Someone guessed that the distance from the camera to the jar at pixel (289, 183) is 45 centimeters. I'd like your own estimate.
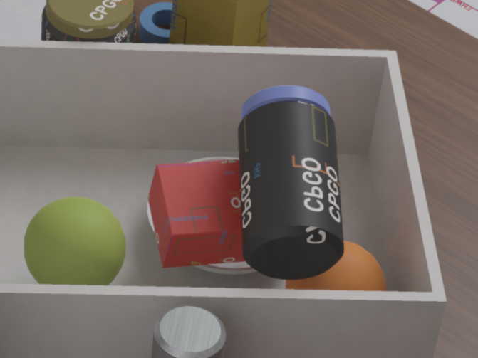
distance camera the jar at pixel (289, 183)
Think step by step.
True size: about 15.6 cm
Endpoints: (286, 85), (294, 279)
Apparent size = sqrt((294 - 286)^2 + (279 - 85)^2) = 194 px
Focal length: about 1880 px
Distance from the camera = focal length * true size / apparent size = 1880 * 15.6 / 194 = 151.2 cm
